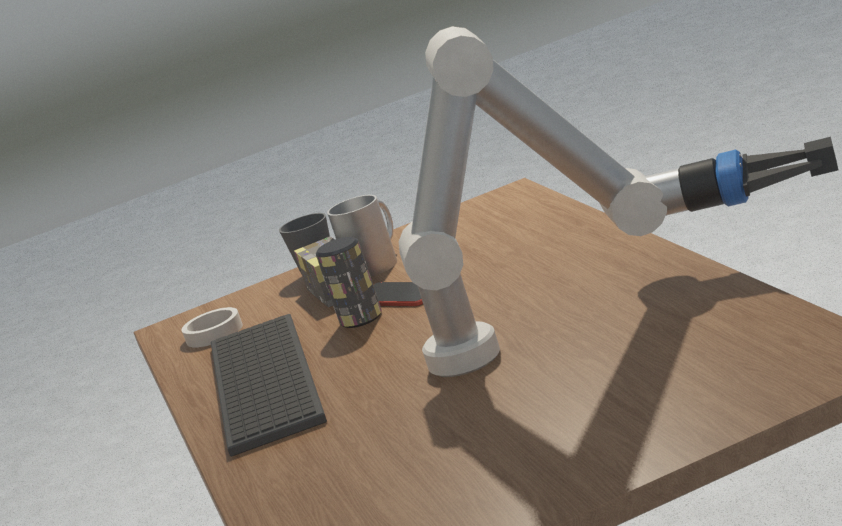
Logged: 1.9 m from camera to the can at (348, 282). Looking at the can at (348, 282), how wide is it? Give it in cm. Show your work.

Distance from the camera: about 190.0 cm (your figure)
Opposite edges: (328, 289), (369, 275)
Apparent span = sqrt((369 - 328)^2 + (289 - 275)^2) = 43 px
Focal length: about 1480 px
Real span = distance from the camera * apparent span / focal length = 190.0 * 43 / 1480 = 5.5 cm
